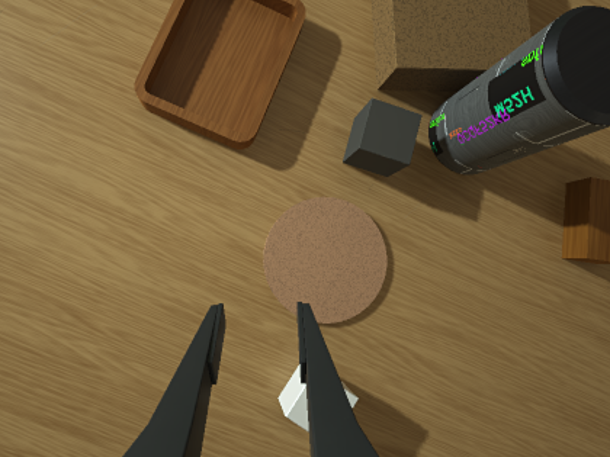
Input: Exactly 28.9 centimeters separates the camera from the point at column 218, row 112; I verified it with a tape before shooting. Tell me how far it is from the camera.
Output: The camera is separated from the point at column 218, row 112 by 28.9 centimeters.
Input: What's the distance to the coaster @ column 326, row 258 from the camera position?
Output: The scene depth at the coaster @ column 326, row 258 is 29.5 centimeters.
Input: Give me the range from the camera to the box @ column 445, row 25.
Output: The z-distance from the camera to the box @ column 445, row 25 is 29.7 centimeters.
